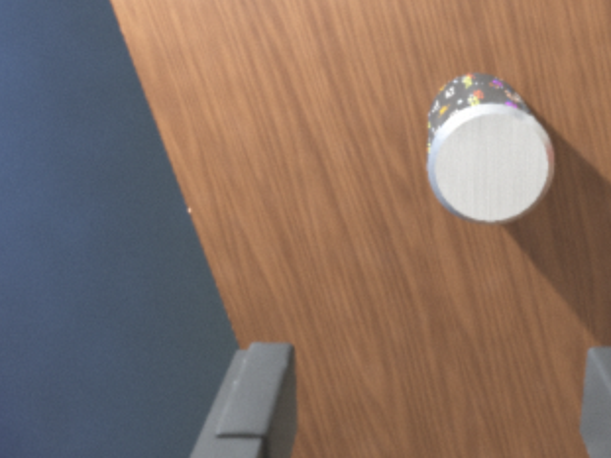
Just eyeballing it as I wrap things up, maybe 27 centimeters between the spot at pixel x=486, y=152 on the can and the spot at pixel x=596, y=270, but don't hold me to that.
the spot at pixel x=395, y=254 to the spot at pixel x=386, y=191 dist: 4.9 centimeters
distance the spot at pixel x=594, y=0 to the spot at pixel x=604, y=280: 20 centimeters
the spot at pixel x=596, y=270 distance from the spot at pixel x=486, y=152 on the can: 19.5 centimeters
